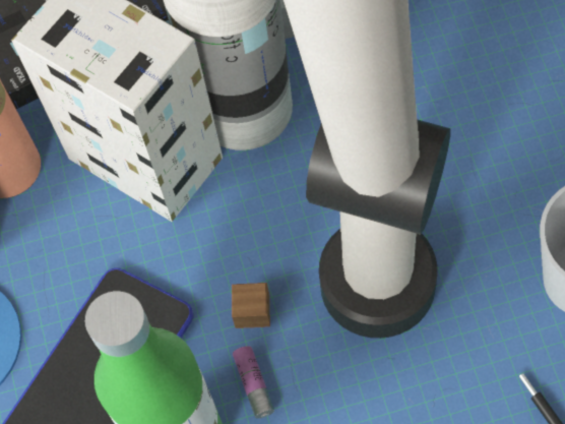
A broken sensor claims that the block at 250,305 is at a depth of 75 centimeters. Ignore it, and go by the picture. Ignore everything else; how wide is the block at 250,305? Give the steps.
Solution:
Depth: about 84.8 cm
Endpoints: (232, 305), (269, 305)
Size in pixels = 269 - 232 = 37 px
Focal length: about 1210 px
Real size = depth * size in pixels / focal length = 84.8 * 37 / 1210 = 2.6 cm
